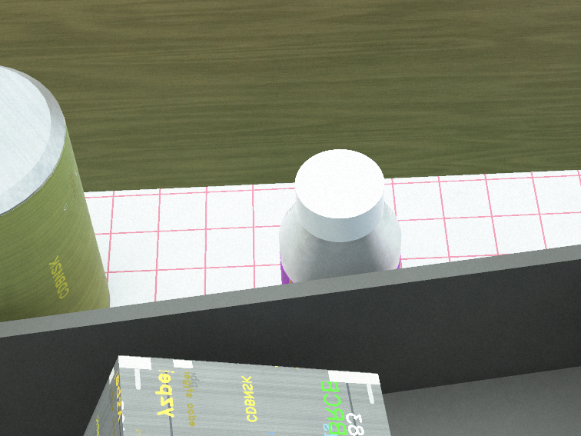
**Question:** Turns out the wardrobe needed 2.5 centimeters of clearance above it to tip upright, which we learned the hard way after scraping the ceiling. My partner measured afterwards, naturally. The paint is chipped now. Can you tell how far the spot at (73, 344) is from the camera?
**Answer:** The camera is 41.7 centimeters from the spot at (73, 344).

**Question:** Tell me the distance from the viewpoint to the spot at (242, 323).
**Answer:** Around 42.1 centimeters.

